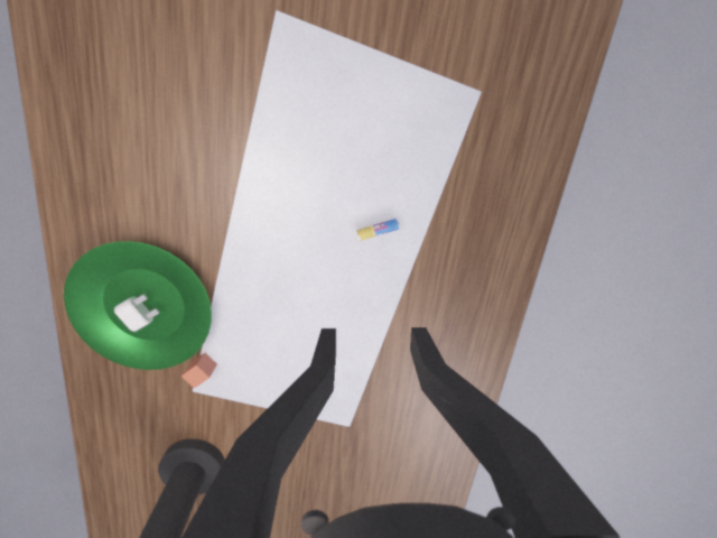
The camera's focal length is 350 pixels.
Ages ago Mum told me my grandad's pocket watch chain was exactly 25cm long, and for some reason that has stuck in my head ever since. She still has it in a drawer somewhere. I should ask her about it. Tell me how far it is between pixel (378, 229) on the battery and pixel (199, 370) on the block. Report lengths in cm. approximately 28.5 cm
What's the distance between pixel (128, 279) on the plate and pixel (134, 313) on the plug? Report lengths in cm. approximately 4.2 cm
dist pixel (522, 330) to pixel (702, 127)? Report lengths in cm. approximately 92.9 cm
